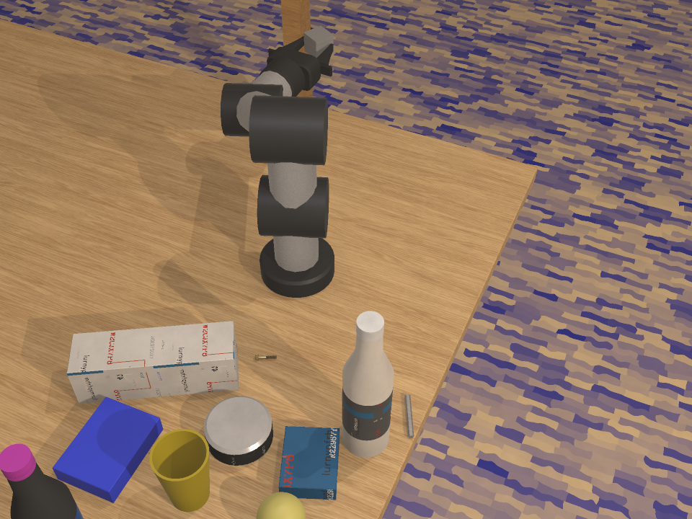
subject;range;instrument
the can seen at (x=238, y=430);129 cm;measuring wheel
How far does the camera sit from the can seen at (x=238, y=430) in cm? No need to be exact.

129 cm

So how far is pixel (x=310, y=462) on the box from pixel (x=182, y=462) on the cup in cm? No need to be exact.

approximately 20 cm

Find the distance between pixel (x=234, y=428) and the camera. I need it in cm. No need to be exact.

approximately 129 cm

